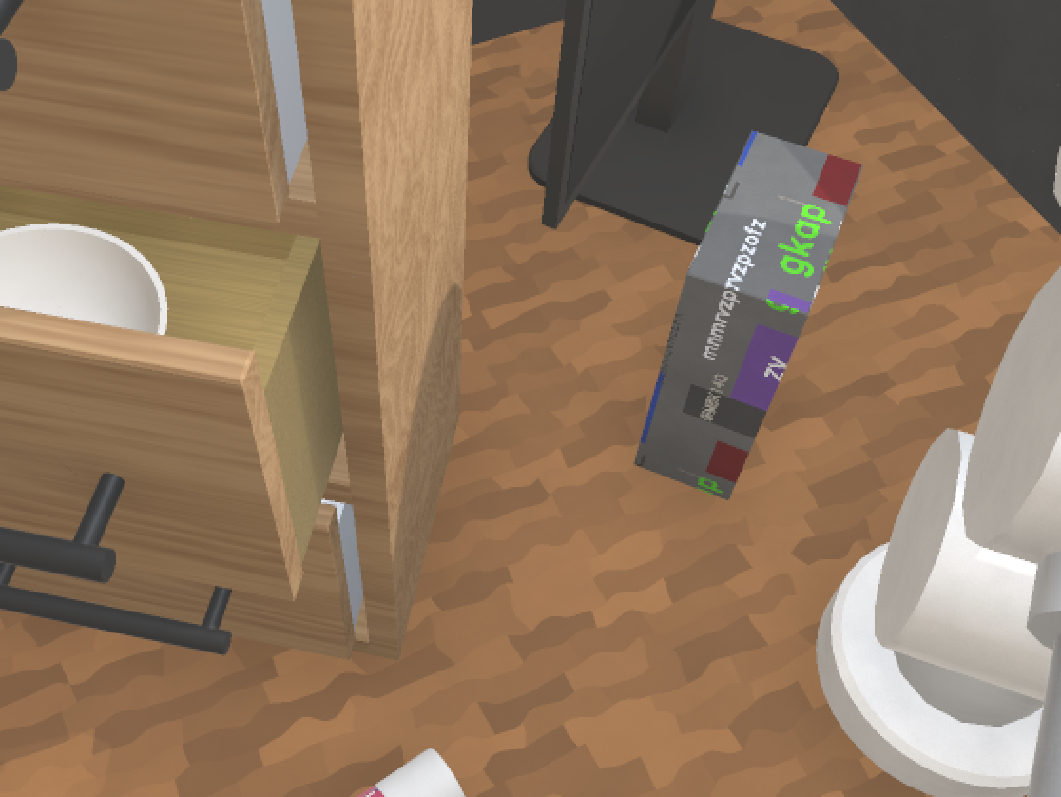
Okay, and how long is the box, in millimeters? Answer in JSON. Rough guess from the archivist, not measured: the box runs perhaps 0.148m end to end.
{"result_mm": 194}
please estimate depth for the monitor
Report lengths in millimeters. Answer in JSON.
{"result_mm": 811}
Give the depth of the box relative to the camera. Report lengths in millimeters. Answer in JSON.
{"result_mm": 530}
